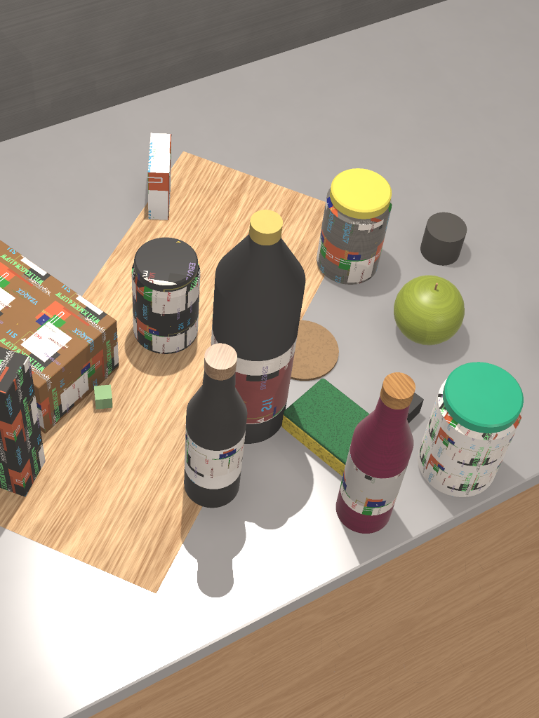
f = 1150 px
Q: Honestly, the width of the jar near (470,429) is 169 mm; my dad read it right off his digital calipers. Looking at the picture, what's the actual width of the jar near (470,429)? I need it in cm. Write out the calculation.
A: Actual size ≈ 16.9 cm, as given
There's nothing to calculate: the width is 16.9 cm.
